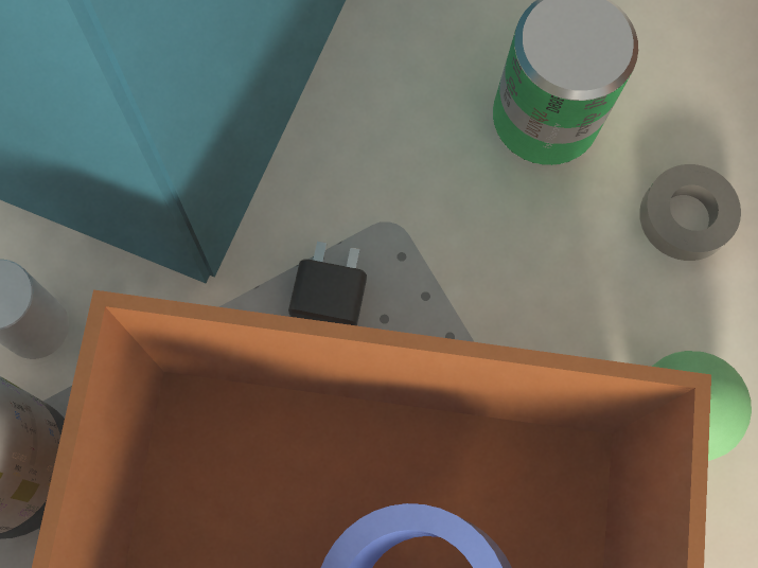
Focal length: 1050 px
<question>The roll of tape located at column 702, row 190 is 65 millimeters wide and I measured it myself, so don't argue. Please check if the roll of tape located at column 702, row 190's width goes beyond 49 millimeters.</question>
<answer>yes</answer>
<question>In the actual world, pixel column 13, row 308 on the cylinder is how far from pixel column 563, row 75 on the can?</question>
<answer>345 millimeters</answer>
